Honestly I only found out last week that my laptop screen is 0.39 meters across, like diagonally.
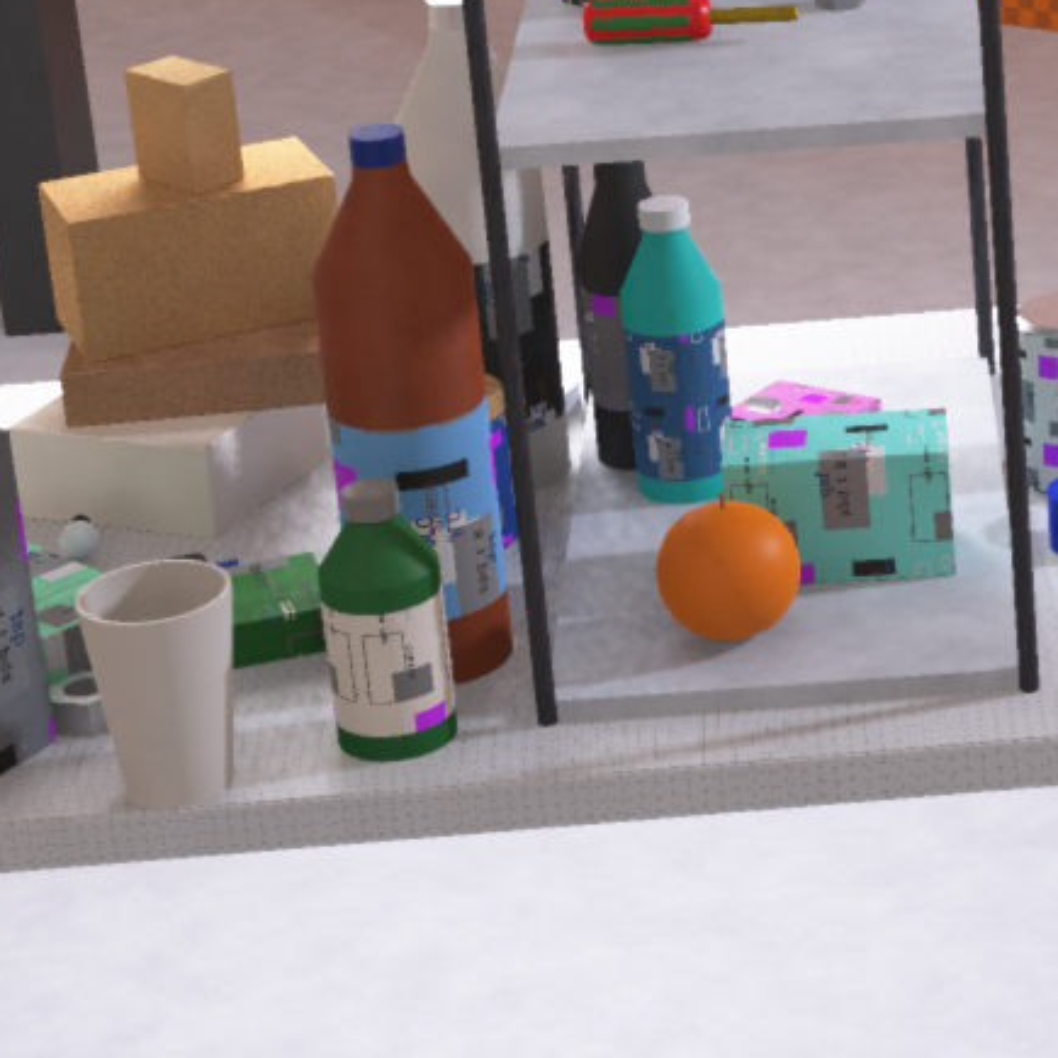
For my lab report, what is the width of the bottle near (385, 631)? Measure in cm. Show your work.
Depth ≈ 198.8 cm
Opposite edges: (323, 627), (444, 613)
Apparent size = sqrt((444 - 323)^2 + (627 - 613)^2) = 122 px
Focal length ≈ 3760 px
Actual size = depth * apparent size / focal length = 198.8 * 122 / 3760 = 6.5 cm
